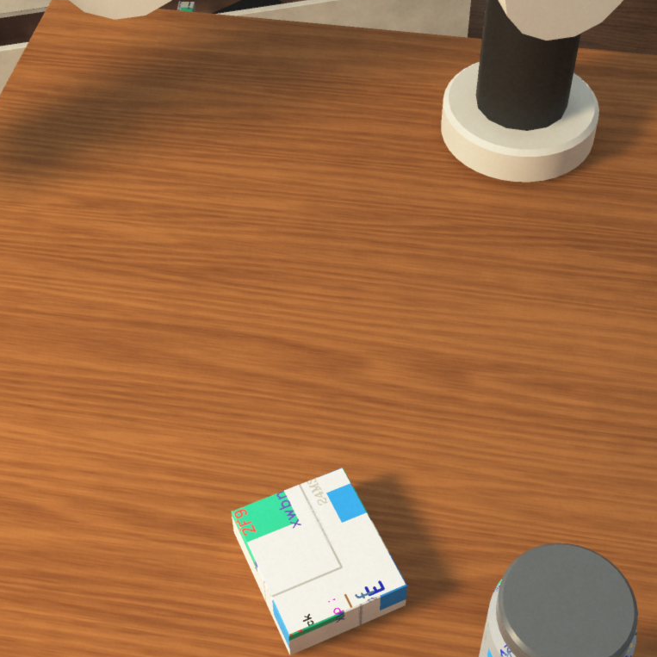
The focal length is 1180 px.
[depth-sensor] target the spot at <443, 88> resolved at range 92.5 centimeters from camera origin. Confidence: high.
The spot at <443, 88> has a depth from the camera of 92.5 centimeters.
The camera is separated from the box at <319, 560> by 63.6 centimeters.
